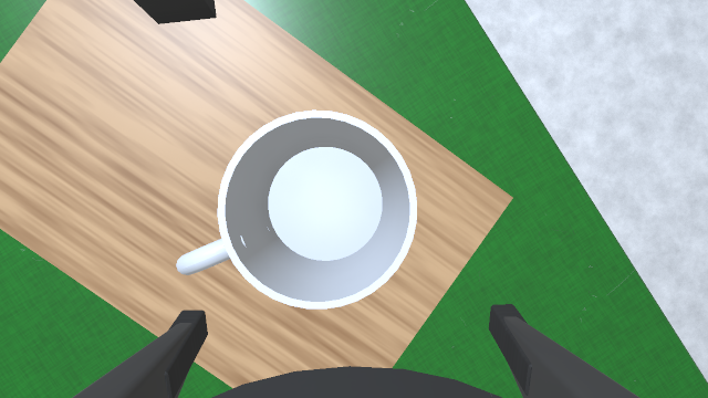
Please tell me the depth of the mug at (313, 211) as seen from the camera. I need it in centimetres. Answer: 26.7
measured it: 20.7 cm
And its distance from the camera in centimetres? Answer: 20.7
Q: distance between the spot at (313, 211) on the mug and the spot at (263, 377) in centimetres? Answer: 8.8
